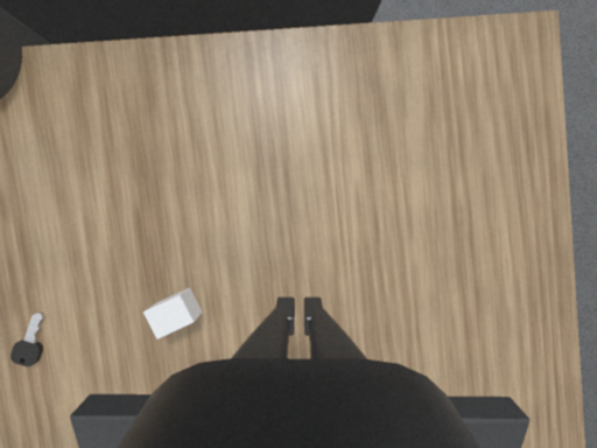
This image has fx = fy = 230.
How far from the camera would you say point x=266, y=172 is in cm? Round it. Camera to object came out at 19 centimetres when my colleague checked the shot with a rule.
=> 19
